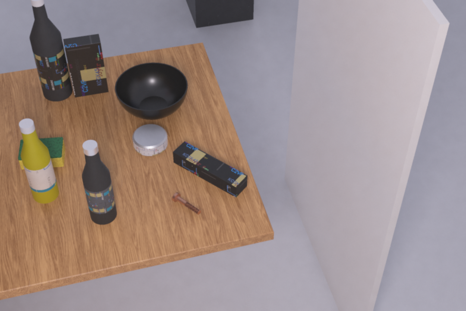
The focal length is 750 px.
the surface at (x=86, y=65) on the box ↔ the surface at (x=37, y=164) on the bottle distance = 37 cm
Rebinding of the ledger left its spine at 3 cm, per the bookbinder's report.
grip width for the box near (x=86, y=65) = 9 cm
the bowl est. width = 18 cm
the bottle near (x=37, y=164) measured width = 6 cm
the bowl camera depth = 199 cm
